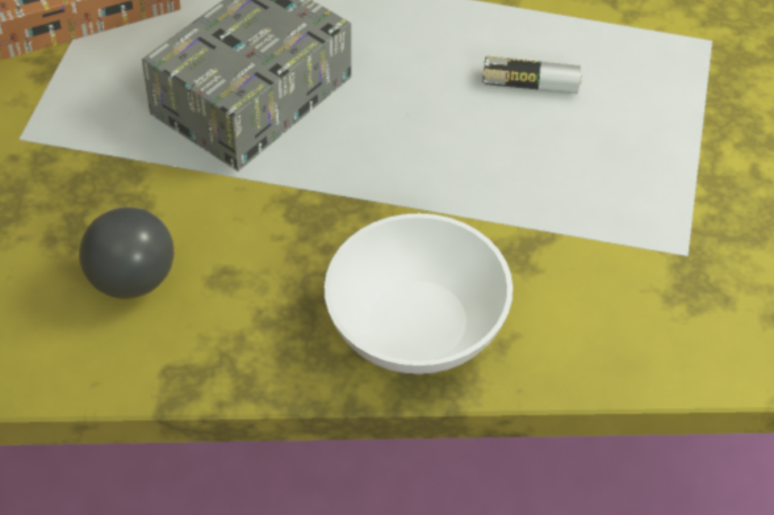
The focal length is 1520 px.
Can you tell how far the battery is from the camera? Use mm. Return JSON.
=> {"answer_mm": 1093}
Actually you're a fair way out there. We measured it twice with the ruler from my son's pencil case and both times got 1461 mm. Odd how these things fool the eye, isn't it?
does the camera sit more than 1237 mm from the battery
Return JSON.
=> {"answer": true}
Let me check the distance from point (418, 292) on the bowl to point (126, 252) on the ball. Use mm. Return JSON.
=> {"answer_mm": 243}
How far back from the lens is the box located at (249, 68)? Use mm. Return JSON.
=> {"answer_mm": 1359}
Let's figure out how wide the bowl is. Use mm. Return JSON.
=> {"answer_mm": 144}
